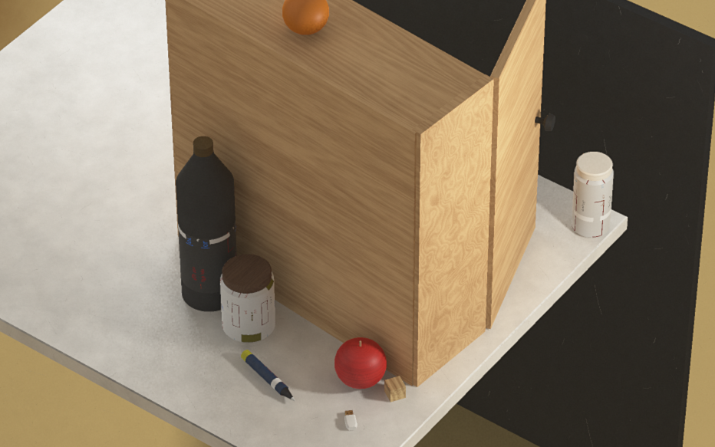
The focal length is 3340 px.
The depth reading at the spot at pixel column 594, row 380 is 6 meters.
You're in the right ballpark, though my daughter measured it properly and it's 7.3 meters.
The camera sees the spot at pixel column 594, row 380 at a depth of 7.3 meters.
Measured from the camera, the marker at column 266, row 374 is 6.2 meters away.
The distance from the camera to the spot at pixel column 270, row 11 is 6 meters.
